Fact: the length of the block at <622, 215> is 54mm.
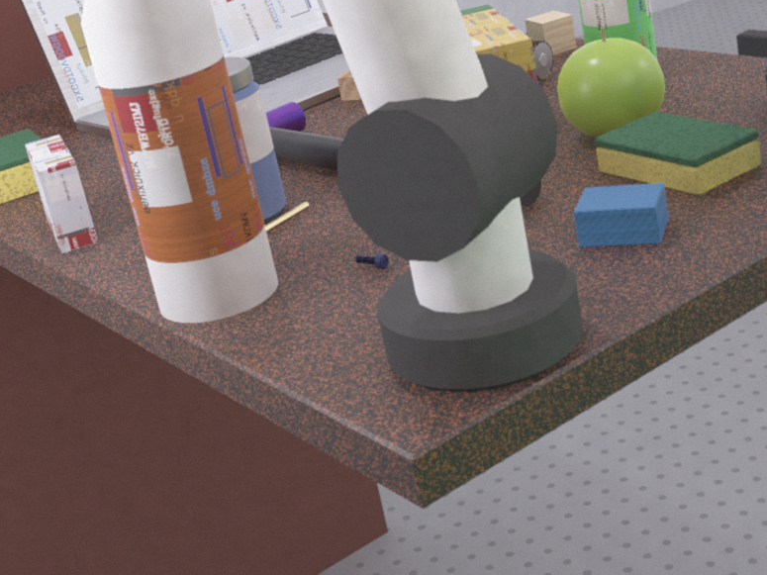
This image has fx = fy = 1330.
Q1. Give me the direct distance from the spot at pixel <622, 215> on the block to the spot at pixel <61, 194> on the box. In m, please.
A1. Straight-line distance, the spot at pixel <622, 215> on the block to the spot at pixel <61, 194> on the box: 0.41 m.

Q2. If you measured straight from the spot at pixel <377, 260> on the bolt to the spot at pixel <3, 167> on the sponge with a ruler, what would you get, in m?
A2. The segment joining the spot at pixel <377, 260> on the bolt and the spot at pixel <3, 167> on the sponge has a length of 0.427 m.

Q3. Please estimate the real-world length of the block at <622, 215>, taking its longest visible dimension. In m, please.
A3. The span of the block at <622, 215> along its longest direction is 0.054 m.

